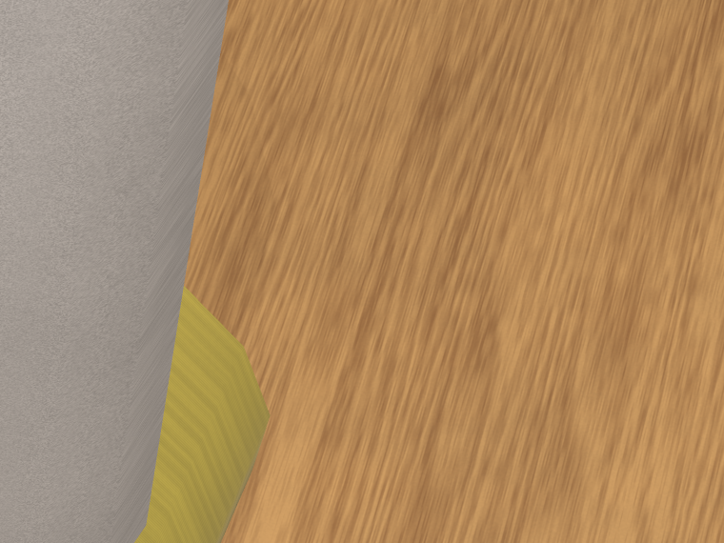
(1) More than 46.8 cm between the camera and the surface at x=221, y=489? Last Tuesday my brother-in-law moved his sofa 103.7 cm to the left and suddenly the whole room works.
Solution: yes
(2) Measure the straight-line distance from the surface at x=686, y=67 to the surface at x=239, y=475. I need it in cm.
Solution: 31.7 cm
